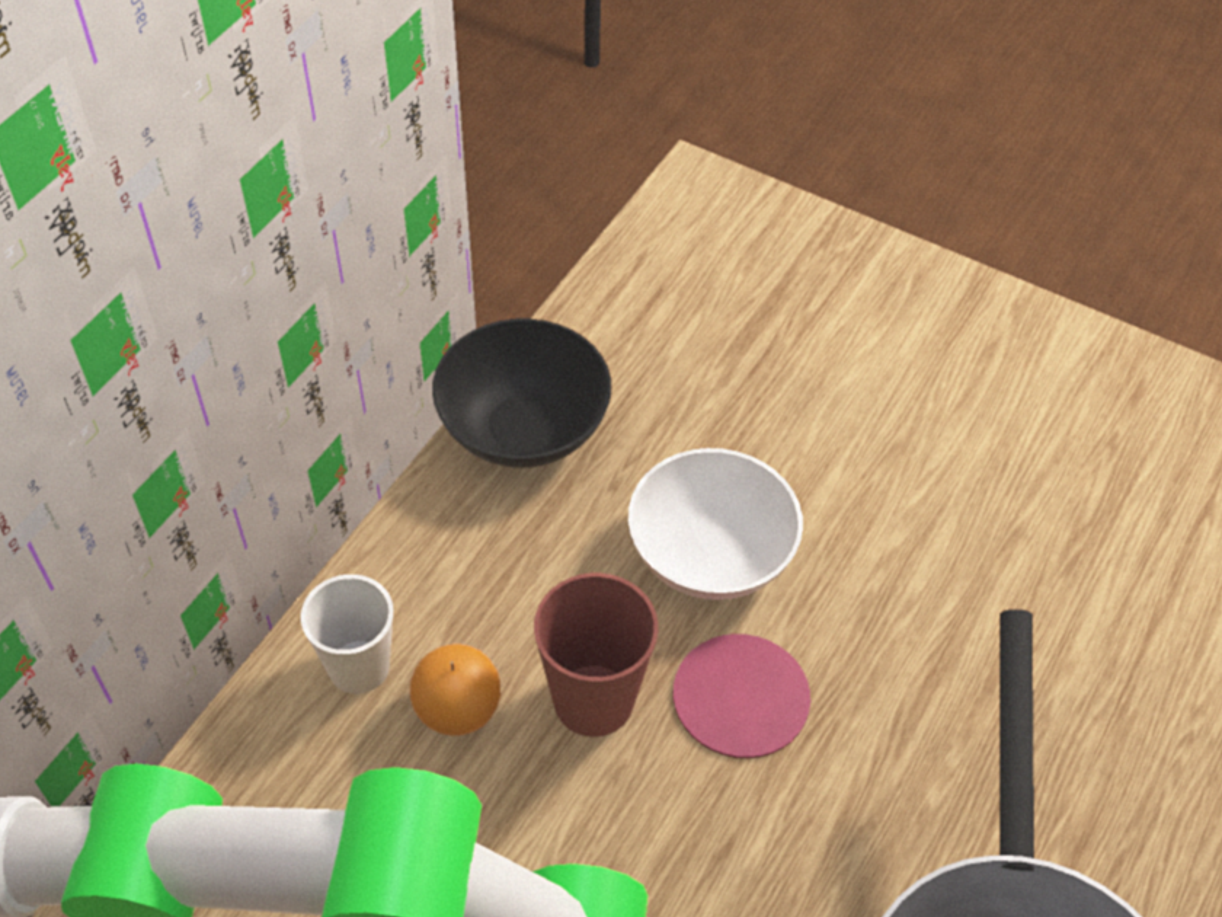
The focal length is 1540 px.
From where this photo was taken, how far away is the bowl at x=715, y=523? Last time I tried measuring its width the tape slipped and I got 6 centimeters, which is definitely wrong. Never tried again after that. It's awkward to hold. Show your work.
Actual span ≈ 13.0 cm
Edge pixels: (657, 464), (772, 580)
Apparent span = √((772 - 657)² + (580 - 464)²) = 163 px
Depth = focal length · actual span / apparent span = 1540 · 13.0 / 163 = 122.8 cm
